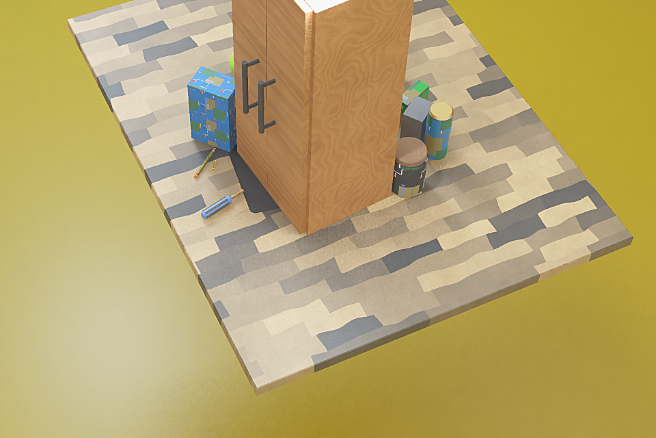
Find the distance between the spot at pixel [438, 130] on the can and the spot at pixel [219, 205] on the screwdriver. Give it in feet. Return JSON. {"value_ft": 1.6}
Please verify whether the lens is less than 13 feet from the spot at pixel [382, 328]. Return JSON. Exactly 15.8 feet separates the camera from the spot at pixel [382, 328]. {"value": false}
